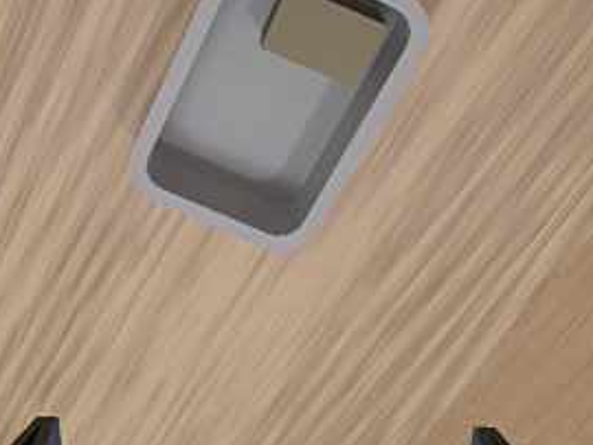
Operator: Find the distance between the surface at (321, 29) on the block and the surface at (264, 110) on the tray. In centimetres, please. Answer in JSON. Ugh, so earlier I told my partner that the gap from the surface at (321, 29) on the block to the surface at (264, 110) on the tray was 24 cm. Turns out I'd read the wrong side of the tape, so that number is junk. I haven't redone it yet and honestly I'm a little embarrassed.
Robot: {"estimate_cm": 5.2}
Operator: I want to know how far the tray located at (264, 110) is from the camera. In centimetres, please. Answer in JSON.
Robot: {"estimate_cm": 32.3}
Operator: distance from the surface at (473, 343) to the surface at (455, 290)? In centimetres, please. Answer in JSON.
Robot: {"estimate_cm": 3.3}
